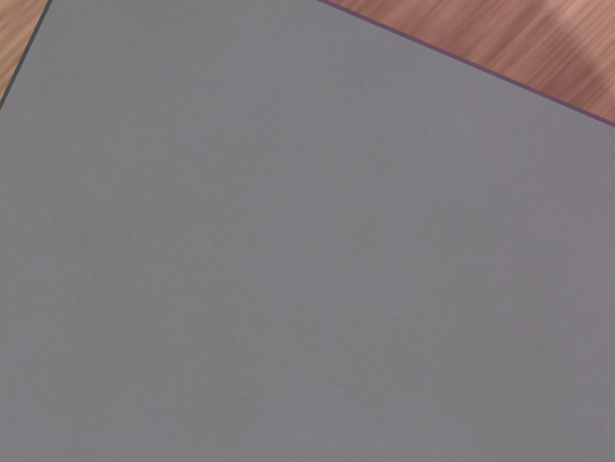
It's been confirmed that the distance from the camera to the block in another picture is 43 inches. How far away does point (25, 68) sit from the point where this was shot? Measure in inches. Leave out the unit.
12

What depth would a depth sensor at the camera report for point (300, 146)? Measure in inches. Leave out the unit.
11.8

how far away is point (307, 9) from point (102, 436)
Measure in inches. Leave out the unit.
2.6

